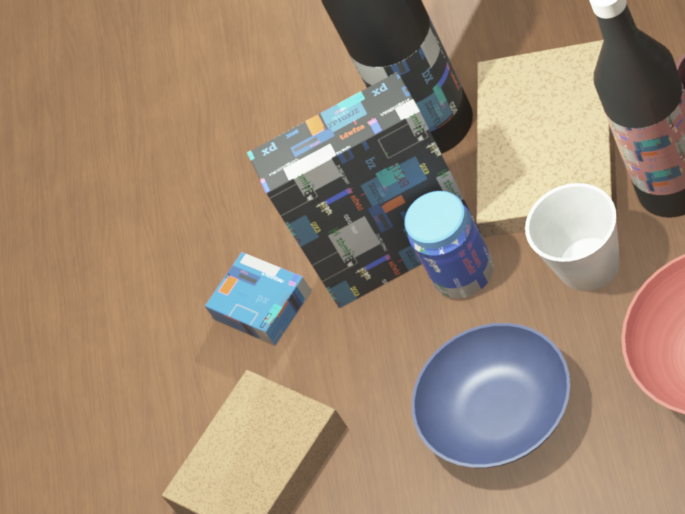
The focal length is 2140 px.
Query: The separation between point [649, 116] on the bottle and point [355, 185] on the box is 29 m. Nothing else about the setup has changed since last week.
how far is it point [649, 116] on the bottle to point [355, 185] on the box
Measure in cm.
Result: That 29 m doesn't fit this picture. I'd estimate 29 cm.
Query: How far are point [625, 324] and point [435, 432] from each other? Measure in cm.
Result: 21 cm
